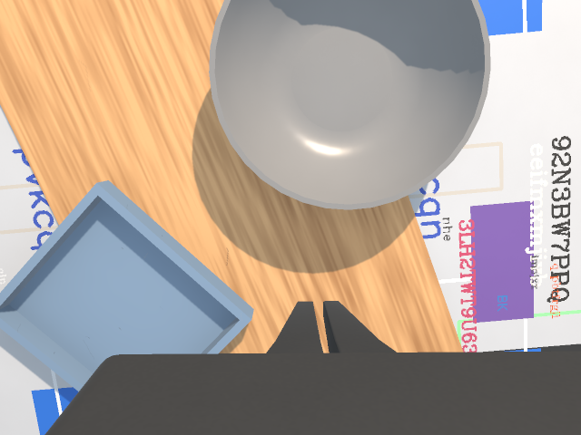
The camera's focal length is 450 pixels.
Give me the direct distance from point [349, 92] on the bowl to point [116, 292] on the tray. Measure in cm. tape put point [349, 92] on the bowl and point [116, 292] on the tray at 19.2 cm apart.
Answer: 19.2 cm
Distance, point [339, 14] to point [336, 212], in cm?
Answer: 11.7 cm
